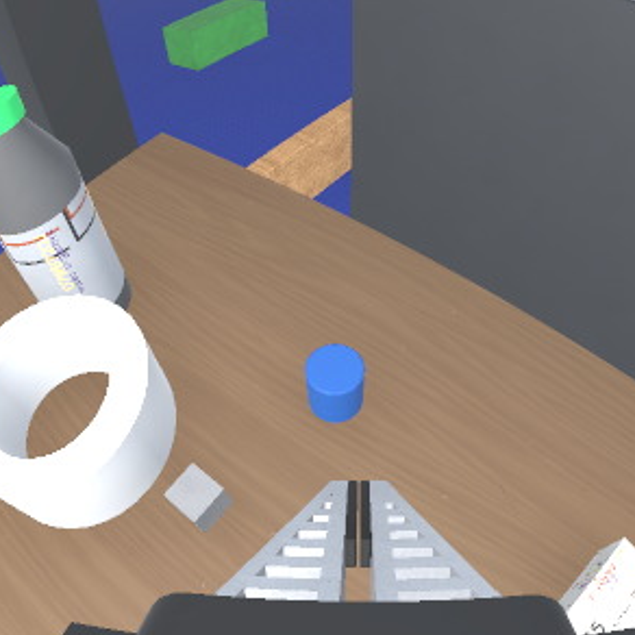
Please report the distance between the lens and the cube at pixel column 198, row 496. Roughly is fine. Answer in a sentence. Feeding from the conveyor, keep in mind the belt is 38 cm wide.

Relative to the camera, the cube at pixel column 198, row 496 sits at a depth of 23 cm.

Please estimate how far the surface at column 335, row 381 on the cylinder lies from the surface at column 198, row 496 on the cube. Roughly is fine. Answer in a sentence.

Between the surface at column 335, row 381 on the cylinder and the surface at column 198, row 496 on the cube, the distance is 8 cm.

